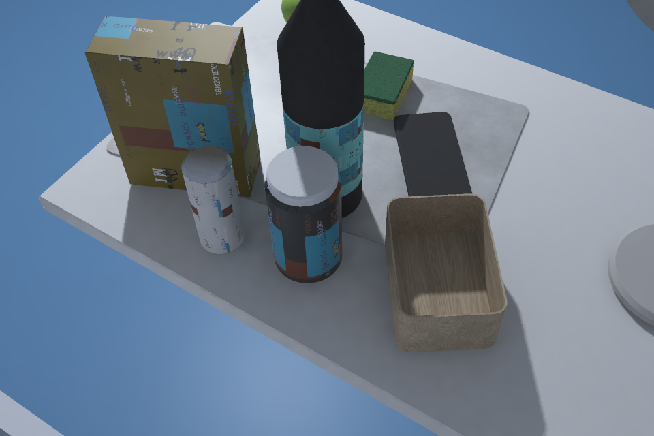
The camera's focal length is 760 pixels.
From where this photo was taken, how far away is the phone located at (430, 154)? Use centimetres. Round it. around 97 cm
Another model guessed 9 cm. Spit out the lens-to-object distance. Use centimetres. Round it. around 97 cm
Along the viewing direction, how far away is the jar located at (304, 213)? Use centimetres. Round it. around 76 cm
